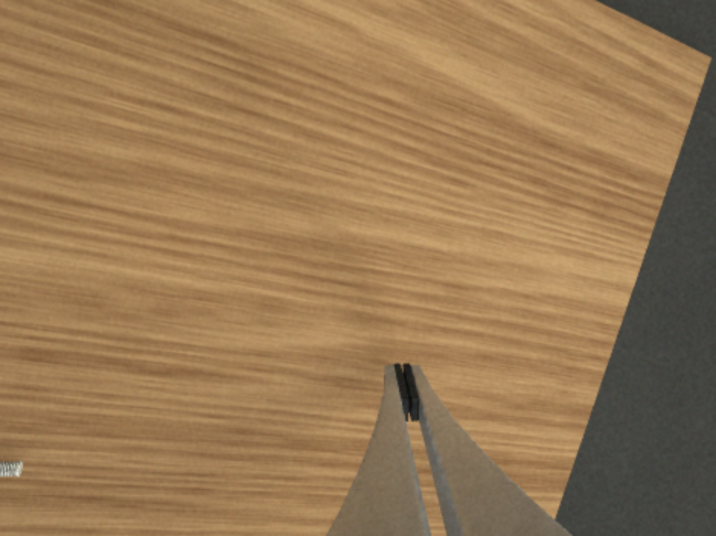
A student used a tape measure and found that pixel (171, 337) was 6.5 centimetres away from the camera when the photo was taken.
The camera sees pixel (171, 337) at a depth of 6.5 centimetres.
